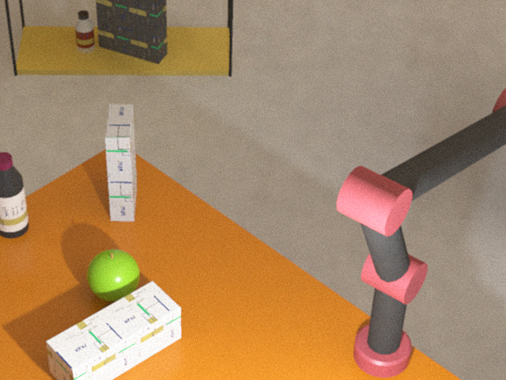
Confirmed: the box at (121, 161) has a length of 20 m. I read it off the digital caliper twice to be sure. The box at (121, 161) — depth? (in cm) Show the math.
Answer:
20 m can't be right, so I'll go by the picture.
Real size ≈ 19.9 cm
Endpoints: (118, 105), (123, 220)
Size in pixels = √((123 − 118)² + (220 − 105)²) = 115 px
Focal length ≈ 1190 px
Distance = focal length × real size ÷ size in pixels = 1190 × 19.9 ÷ 115 = 205.9 cm
